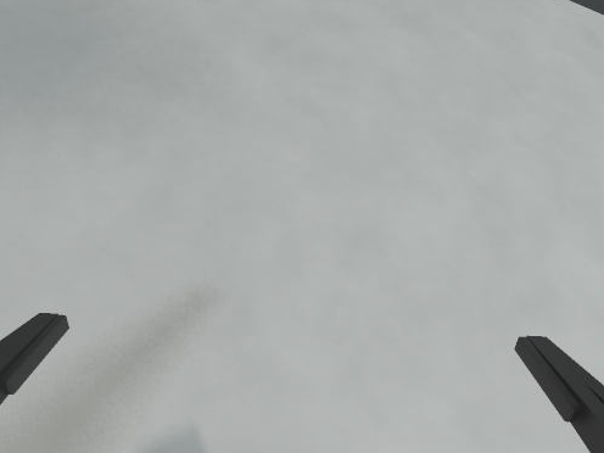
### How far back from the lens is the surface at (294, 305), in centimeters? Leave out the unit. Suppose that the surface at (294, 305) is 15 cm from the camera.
15

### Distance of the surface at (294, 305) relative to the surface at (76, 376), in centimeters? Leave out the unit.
7.6

